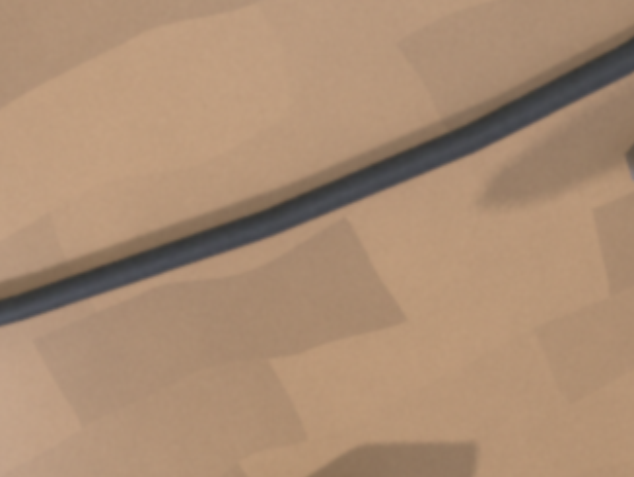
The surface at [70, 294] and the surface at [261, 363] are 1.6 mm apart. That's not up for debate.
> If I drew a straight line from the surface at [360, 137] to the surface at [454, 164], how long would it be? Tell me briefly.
They're about 19 mm apart.
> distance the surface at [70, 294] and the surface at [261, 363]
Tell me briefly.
That 1.6 mm doesn't fit this picture. I'd estimate 43 mm.
